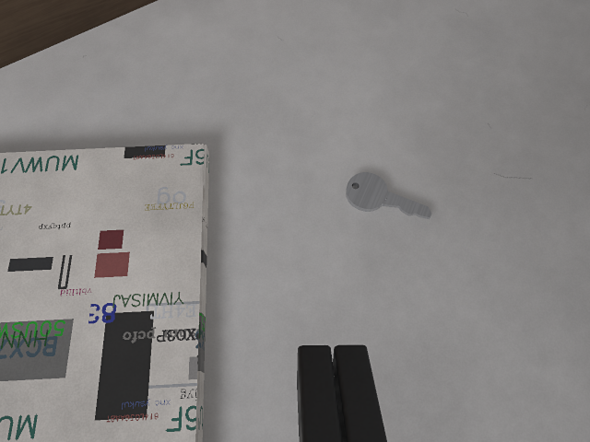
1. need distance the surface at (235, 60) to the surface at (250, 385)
About 0.196 m apart.
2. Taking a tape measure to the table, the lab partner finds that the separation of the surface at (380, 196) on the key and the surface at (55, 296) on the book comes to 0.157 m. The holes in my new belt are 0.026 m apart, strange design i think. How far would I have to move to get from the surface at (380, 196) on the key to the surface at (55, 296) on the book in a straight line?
The answer is 0.157 m.
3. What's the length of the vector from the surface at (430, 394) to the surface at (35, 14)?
0.607 m
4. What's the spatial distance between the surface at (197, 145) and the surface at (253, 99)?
I get 0.046 m.
